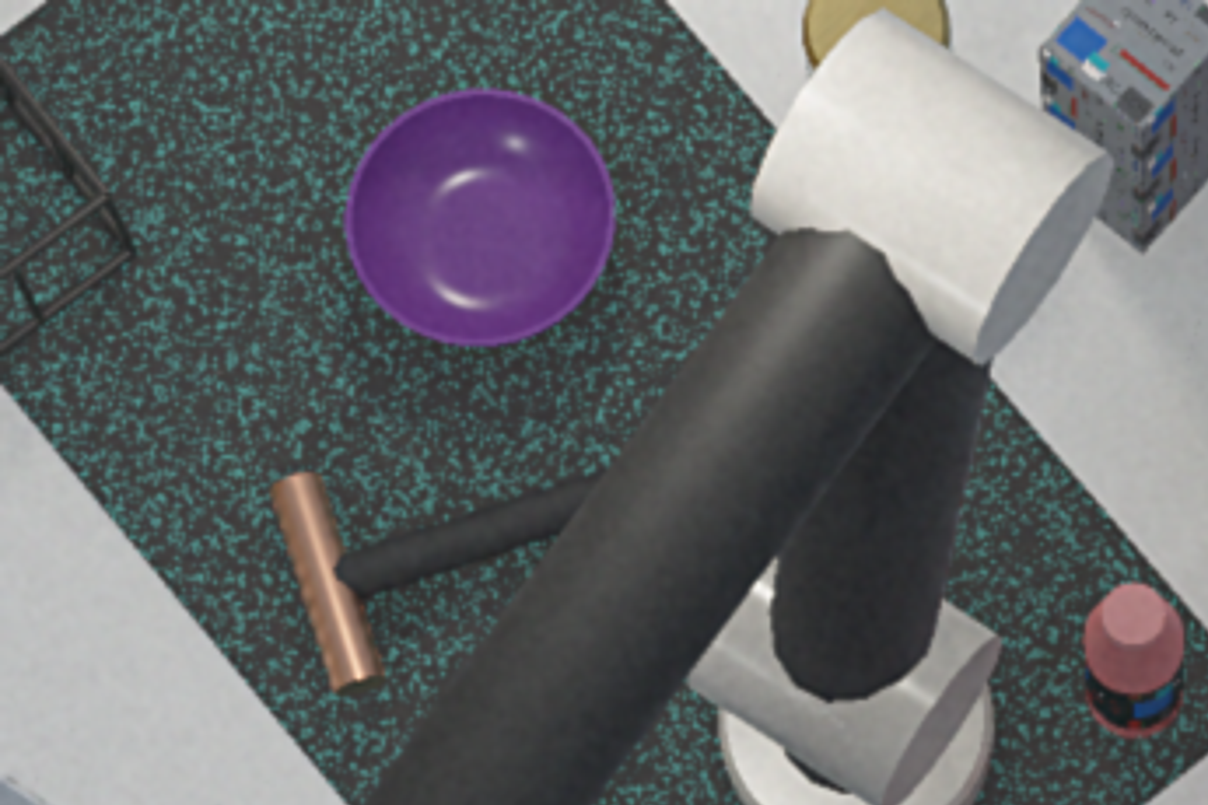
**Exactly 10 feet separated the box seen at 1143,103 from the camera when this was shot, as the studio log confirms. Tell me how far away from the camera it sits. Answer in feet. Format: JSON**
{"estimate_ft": 10}

